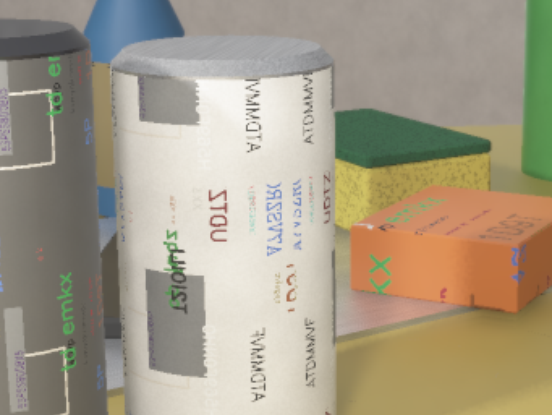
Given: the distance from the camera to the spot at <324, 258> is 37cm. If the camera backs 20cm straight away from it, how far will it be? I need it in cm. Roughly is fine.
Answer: 57
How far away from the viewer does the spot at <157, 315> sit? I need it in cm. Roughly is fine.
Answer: 36
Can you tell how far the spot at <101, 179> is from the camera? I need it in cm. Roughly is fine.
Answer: 63
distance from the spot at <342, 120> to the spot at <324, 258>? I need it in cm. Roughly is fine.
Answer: 29
